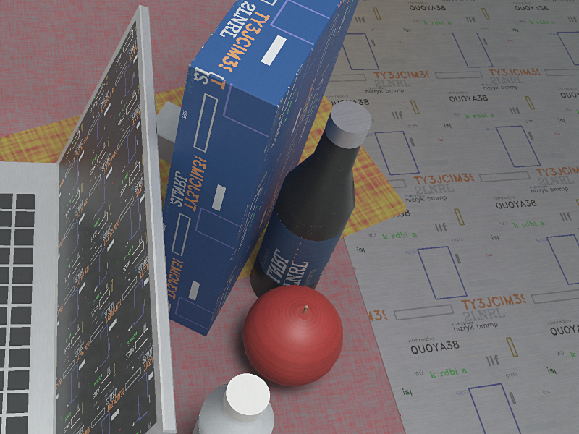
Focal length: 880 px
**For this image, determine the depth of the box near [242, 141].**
Depth: 552 mm.

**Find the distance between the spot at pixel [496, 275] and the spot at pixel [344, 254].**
Just about 1257 mm.

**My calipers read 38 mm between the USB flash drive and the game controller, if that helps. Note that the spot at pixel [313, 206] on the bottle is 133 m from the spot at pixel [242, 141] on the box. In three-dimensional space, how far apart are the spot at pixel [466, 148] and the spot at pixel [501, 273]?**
Roughly 367 mm.

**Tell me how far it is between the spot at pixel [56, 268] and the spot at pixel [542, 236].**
Estimated: 1592 mm.

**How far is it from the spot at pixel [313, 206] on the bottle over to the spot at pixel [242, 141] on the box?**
Roughly 133 mm. The 133 m figure must have the wrong number or unit.

